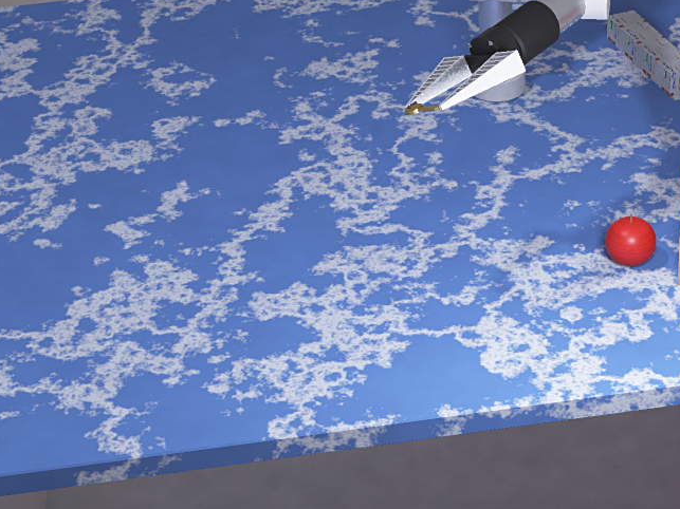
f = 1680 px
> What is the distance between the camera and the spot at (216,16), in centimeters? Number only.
260
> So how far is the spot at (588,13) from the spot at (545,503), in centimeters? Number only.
126
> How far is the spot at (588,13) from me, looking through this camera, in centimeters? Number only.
189
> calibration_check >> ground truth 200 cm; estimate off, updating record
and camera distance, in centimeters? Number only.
200
